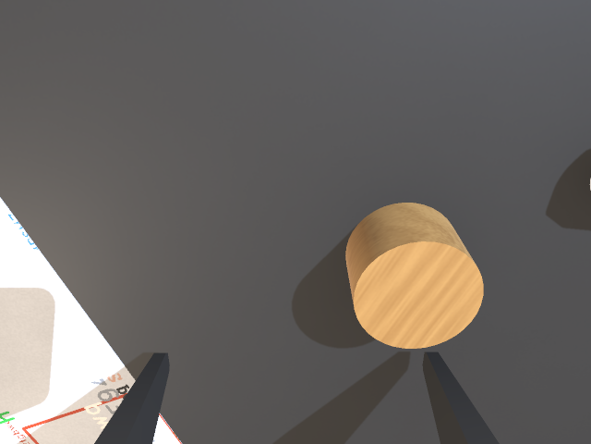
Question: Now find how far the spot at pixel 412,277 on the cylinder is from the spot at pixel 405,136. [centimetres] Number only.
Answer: 3.3

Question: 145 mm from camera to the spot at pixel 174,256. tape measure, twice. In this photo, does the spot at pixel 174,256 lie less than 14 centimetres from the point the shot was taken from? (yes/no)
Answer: no

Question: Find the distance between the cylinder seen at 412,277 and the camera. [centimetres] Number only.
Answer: 12.2

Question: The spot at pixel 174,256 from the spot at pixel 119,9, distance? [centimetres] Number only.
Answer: 6.6

